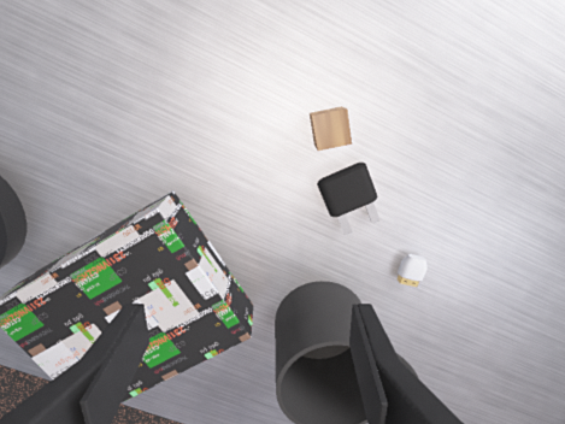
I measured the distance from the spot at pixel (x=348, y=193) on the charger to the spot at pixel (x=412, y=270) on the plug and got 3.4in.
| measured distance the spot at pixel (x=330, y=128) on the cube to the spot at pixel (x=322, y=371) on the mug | 8.1in. |
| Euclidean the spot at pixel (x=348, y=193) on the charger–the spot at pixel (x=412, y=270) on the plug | 3.4in. |
